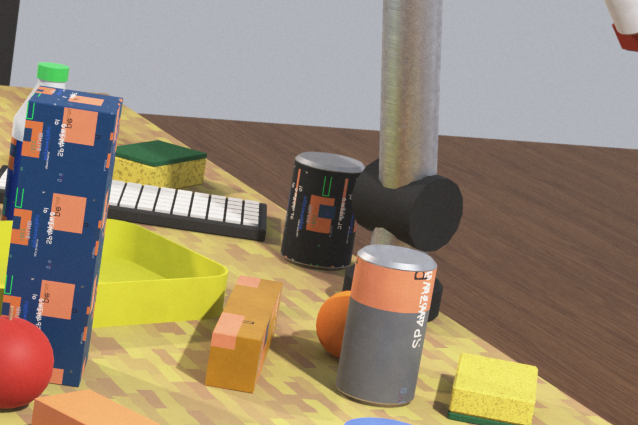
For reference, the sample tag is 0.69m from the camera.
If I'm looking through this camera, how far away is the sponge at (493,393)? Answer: approximately 1.57m
